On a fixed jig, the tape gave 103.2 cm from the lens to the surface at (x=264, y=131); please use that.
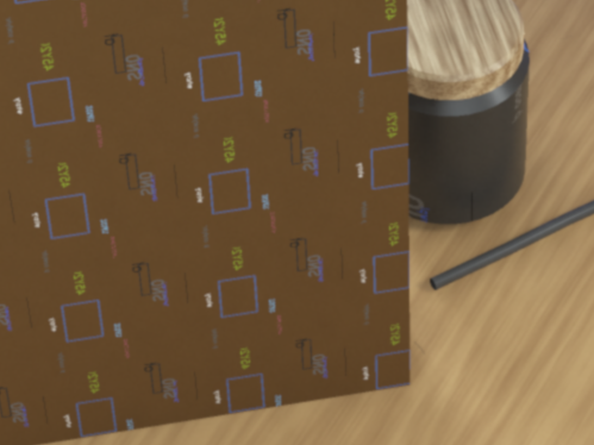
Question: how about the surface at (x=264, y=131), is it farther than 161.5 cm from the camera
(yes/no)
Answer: no

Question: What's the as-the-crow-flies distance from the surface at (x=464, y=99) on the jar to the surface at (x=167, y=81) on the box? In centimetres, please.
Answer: 18.8 cm

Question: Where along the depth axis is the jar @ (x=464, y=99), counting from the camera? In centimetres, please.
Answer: 115.6 cm

